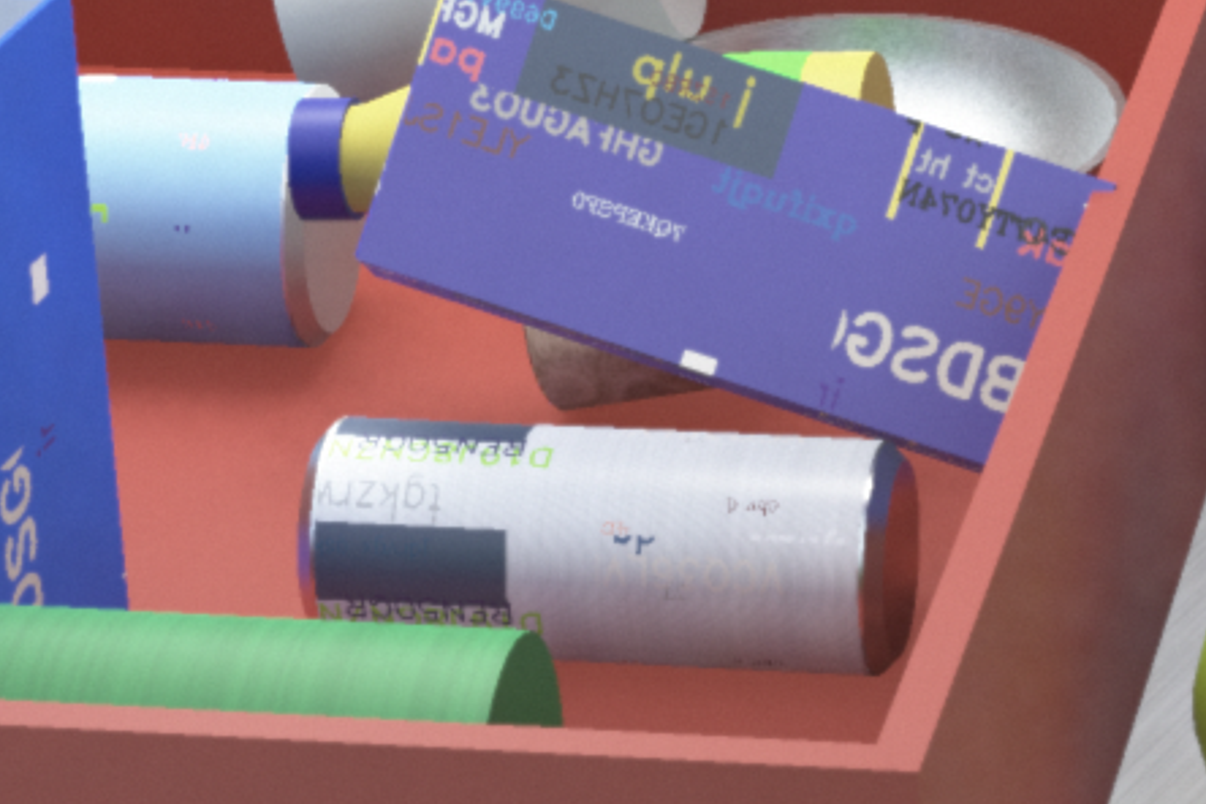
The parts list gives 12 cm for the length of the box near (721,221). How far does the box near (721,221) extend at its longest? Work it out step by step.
Actual span ≈ 12.0 cm (given)
Answer: 12.0 cm
